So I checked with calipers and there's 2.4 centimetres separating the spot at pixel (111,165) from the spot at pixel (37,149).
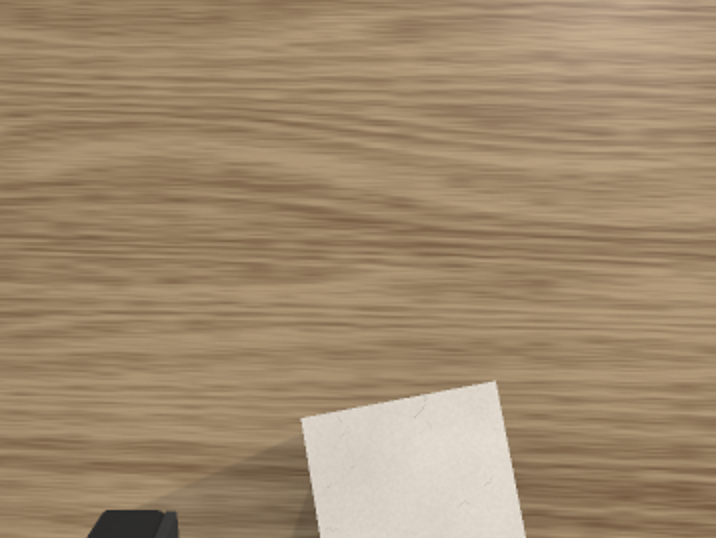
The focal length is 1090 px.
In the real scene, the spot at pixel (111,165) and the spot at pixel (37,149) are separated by 2.4 centimetres, point to point.
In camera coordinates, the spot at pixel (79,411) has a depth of 33.7 centimetres.
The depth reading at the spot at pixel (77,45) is 35.3 centimetres.
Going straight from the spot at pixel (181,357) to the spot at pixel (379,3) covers 12.5 centimetres.
